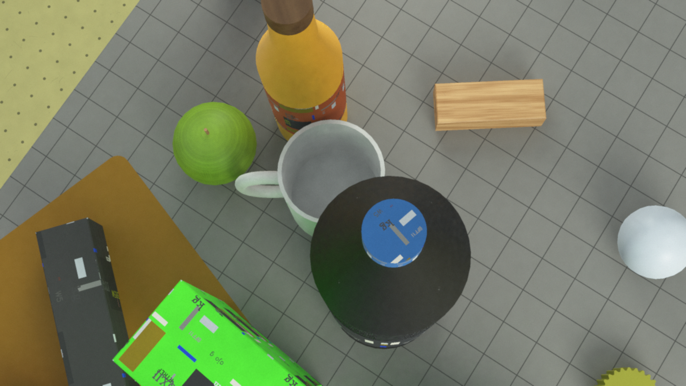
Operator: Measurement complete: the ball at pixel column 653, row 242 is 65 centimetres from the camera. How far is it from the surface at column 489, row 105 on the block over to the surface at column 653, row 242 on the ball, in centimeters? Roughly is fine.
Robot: It comes to 17 centimetres.
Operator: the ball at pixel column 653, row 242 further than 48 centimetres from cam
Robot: Yes
